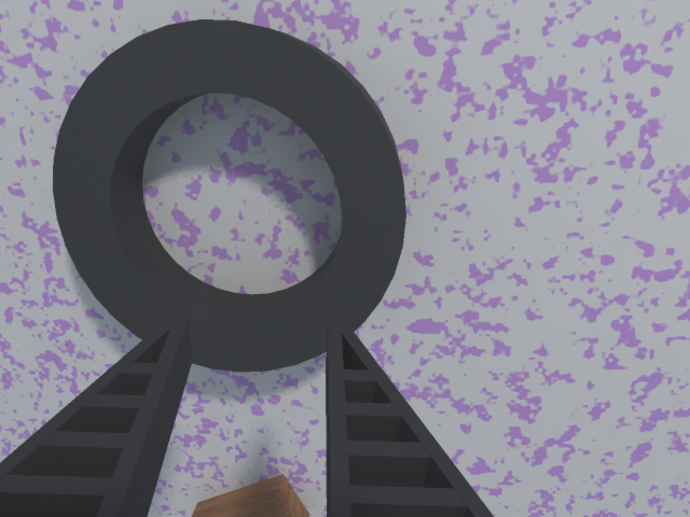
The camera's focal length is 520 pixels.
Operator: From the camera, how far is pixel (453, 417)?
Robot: About 8.3 inches.
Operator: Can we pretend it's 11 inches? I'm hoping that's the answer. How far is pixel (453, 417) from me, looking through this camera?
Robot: About 8.3 inches.
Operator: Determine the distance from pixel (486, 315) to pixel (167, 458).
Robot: About 6.1 inches.
